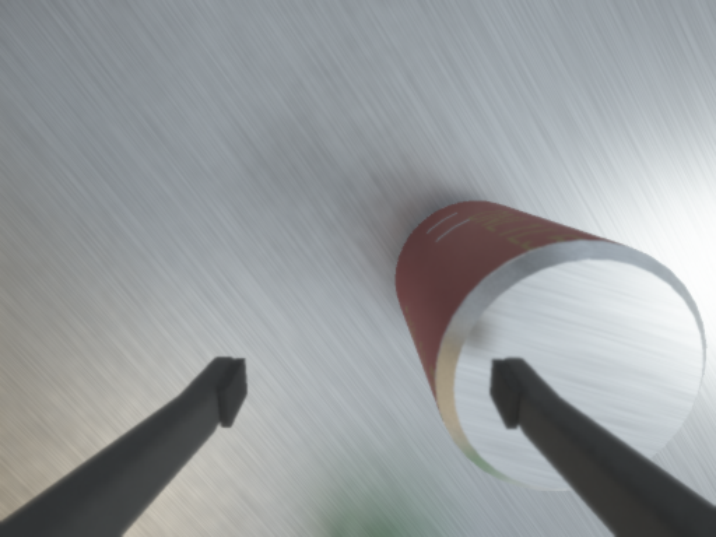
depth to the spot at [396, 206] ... 220 millimeters
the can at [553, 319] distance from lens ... 118 millimeters
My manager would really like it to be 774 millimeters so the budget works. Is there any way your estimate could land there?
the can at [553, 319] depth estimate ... 118 millimeters
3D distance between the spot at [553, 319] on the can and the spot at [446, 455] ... 162 millimeters
